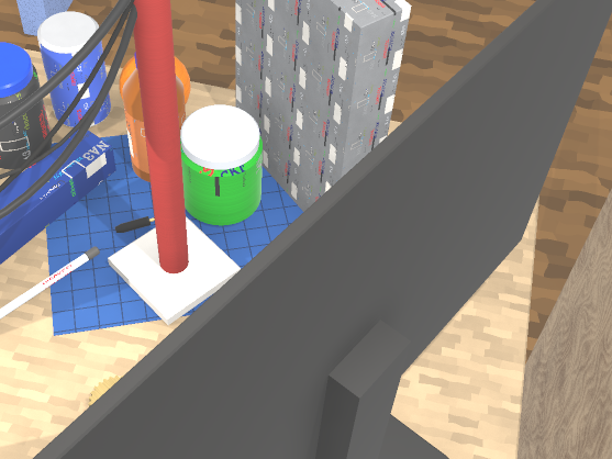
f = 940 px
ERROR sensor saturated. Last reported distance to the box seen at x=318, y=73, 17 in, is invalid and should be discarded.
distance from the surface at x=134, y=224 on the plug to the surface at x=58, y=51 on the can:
8 in
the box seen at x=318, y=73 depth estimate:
34 in
